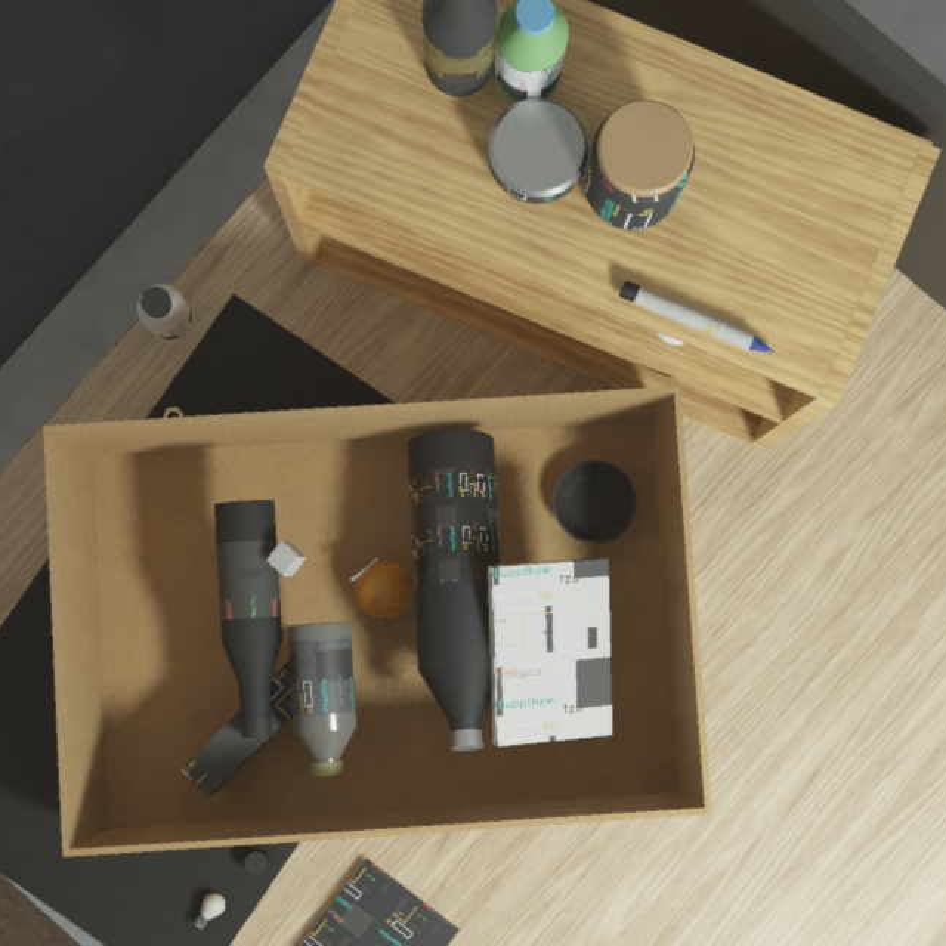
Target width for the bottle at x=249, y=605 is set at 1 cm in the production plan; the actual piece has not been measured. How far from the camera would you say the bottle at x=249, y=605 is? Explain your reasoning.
Physical span ≈ 5.9 cm
Opposite edges: (220, 620), (280, 616)
Apparent span = sqrt((280 - 220)^2 + (620 - 616)^2) = 60 px
Focal length ≈ 1970 px
Depth = focal length * physical span / apparent span = 1970 * 5.9 / 60 = 193.7 cm
